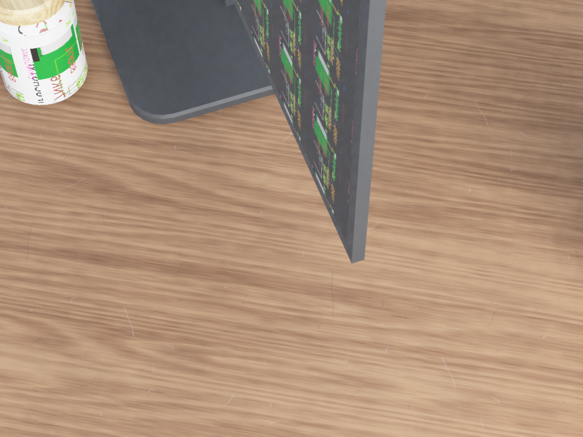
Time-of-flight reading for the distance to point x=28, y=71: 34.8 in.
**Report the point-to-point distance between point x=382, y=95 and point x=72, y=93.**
8.6 in

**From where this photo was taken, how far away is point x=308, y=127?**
30.1 in

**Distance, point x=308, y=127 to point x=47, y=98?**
9.2 in

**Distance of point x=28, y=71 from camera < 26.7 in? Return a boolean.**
False

